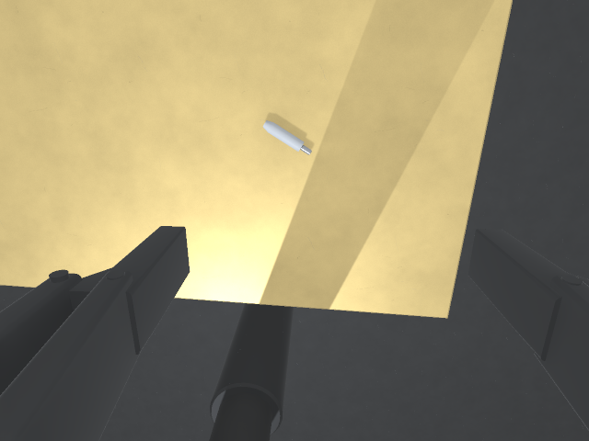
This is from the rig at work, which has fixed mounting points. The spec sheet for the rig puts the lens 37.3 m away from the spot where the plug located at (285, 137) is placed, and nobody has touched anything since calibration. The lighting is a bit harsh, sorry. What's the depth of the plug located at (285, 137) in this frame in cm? I think there's been a mix-up: it looks like 37.3 centimeters, not 37.3 m.
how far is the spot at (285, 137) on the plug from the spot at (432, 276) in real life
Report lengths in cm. approximately 21.7 centimeters
